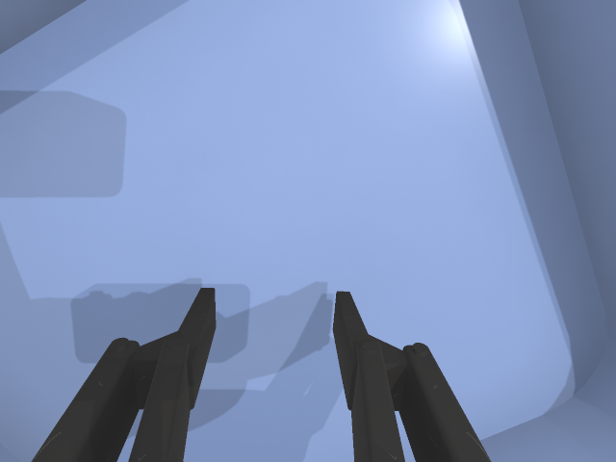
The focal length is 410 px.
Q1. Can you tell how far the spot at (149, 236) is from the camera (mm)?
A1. 157 millimeters

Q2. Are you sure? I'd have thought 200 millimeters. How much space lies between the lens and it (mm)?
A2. 157 millimeters

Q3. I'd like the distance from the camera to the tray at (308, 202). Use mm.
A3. 155 millimeters

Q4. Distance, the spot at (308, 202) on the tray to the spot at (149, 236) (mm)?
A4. 63 millimeters

